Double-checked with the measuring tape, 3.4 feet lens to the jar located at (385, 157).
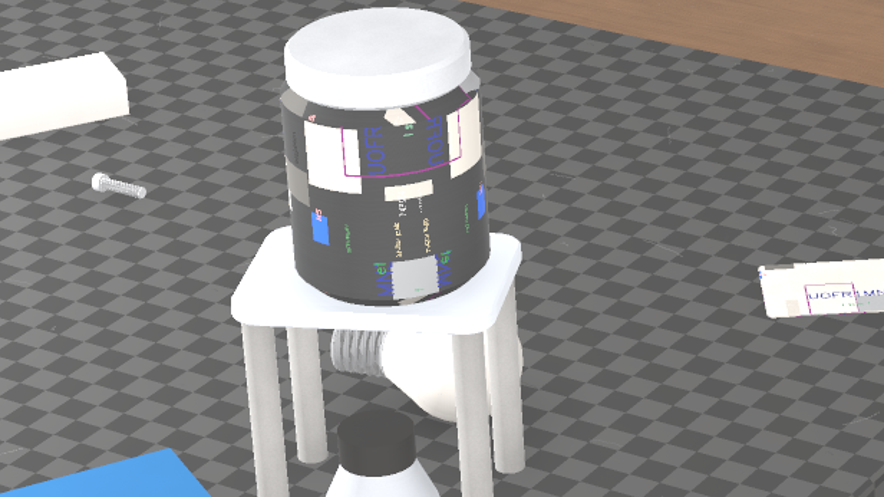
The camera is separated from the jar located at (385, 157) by 3.4 feet.
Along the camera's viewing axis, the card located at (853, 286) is 4 feet out.
